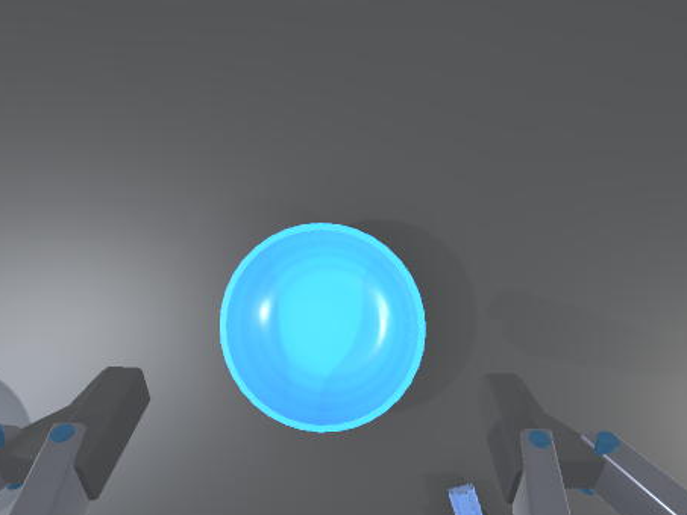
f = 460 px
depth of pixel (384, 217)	22.3 cm.
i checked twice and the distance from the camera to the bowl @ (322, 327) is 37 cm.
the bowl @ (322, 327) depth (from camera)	37 cm.
